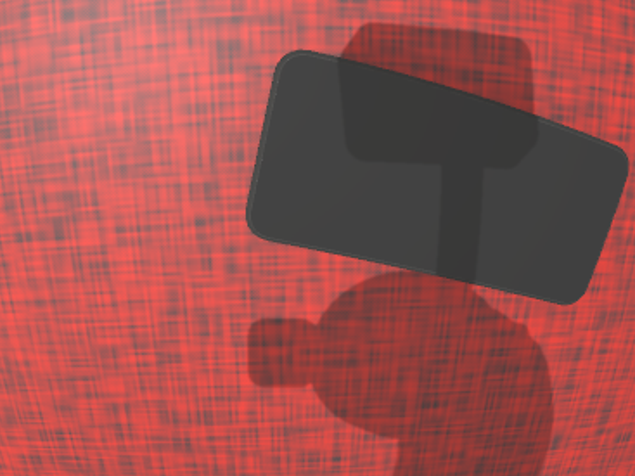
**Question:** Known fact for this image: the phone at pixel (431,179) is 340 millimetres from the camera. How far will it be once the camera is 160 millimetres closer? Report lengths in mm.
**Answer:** 180 millimetres

